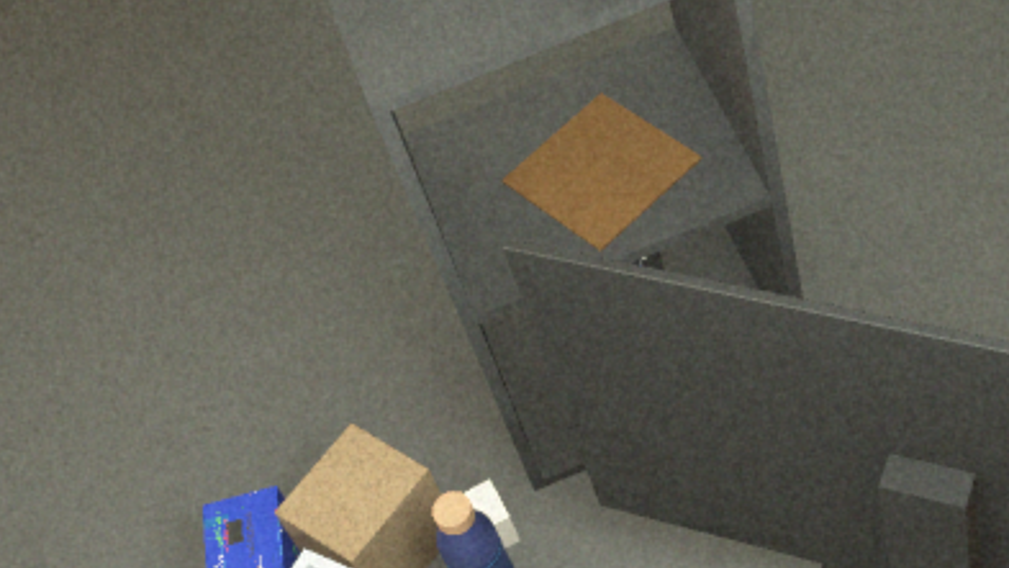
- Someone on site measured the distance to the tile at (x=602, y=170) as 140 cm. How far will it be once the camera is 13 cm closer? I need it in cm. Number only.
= 127
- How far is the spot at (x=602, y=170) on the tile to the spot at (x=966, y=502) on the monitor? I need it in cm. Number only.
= 40.1
